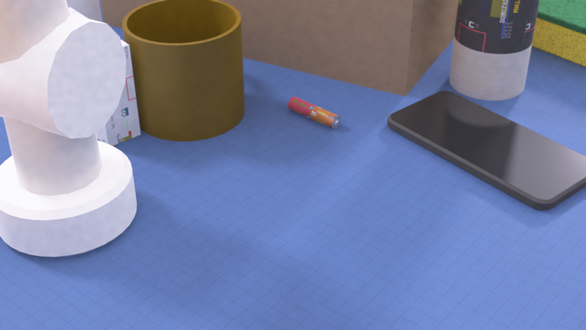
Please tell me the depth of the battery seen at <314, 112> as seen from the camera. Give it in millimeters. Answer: 604 millimetres
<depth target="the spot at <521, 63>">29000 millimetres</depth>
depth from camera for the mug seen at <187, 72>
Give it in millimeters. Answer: 557 millimetres
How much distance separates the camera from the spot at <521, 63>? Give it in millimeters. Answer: That 29000 millimetres doesn't fit this picture. I'd estimate 624 millimetres.
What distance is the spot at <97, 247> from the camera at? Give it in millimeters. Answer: 486 millimetres
